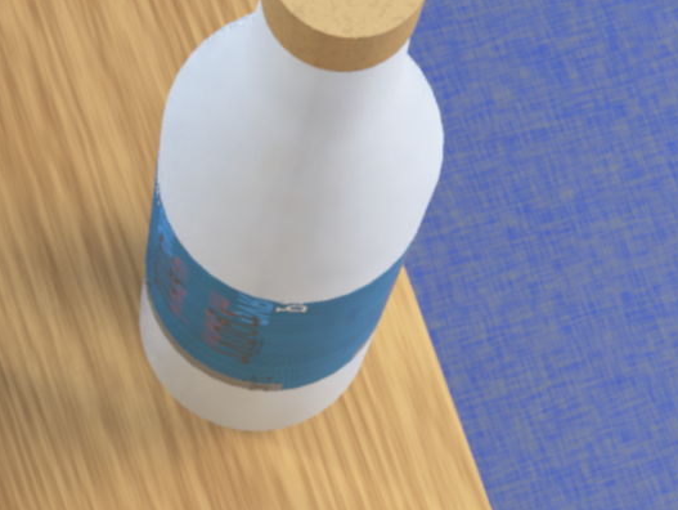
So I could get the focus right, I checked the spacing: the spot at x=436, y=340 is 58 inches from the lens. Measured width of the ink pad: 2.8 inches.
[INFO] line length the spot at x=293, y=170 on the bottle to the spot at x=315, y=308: 2.4 inches
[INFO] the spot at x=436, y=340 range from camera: 58 inches
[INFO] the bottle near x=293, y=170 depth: 21.5 inches
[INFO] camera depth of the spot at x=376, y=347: 28.1 inches
